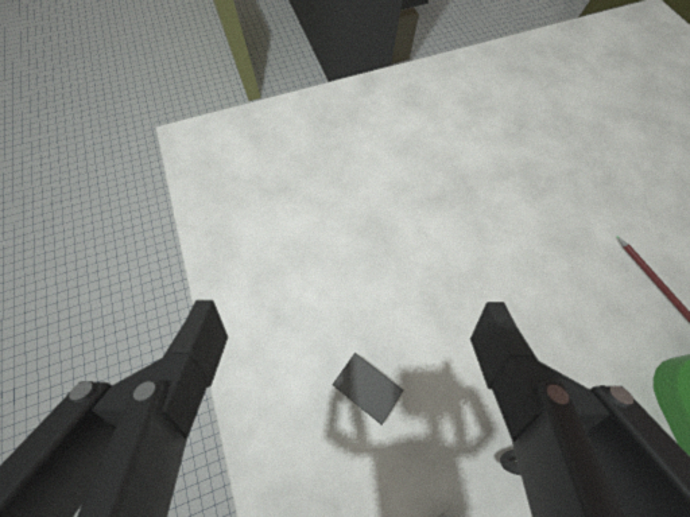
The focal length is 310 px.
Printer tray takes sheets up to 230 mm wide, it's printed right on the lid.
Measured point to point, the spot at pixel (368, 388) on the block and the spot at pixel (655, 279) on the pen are 395 mm apart.
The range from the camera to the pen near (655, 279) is 392 mm.
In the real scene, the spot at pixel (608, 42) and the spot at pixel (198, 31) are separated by 1728 mm, point to point.
